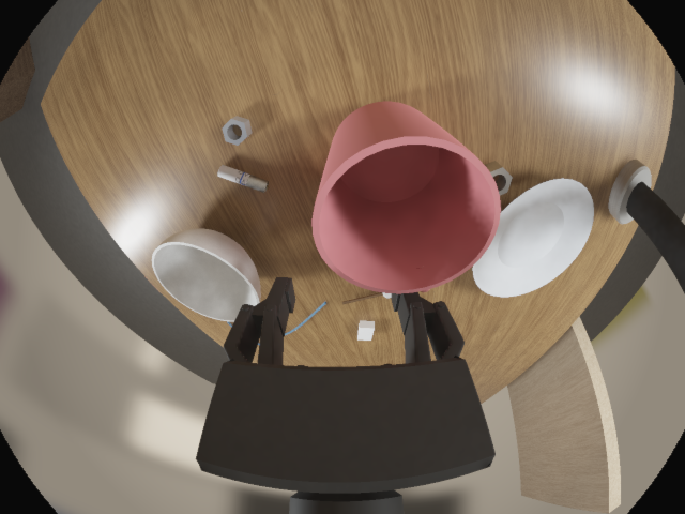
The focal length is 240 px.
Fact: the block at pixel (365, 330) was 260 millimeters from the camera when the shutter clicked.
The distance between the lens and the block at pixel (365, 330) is 260 millimeters.
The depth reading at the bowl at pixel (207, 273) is 208 millimeters.
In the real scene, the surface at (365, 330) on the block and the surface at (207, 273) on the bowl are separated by 180 millimeters, point to point.
